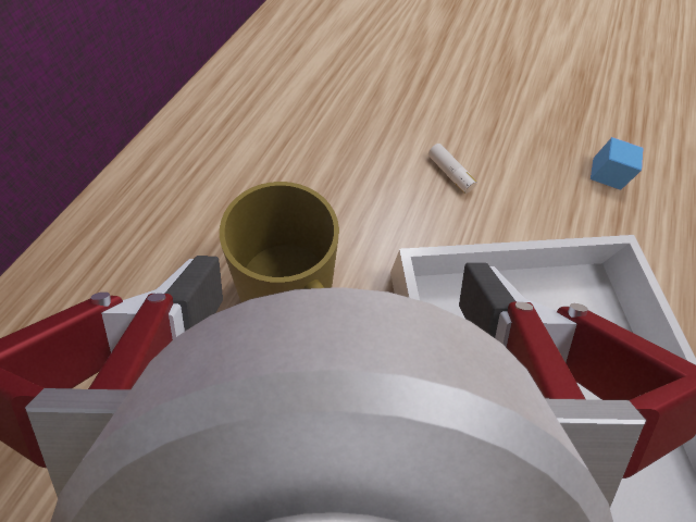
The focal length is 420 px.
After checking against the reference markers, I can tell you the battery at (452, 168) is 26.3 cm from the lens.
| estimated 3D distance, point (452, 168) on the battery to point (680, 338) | 14.7 cm |
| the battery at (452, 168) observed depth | 26.3 cm |
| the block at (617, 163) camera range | 26.4 cm |
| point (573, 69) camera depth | 33.6 cm |
